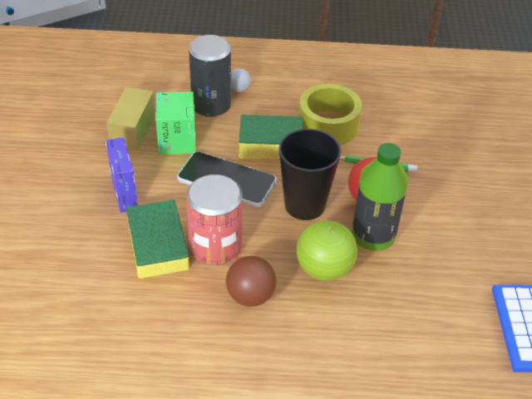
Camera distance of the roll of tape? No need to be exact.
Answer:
1.35 m.
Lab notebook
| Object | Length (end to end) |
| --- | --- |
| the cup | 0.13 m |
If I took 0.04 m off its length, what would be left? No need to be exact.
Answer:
0.09 m.
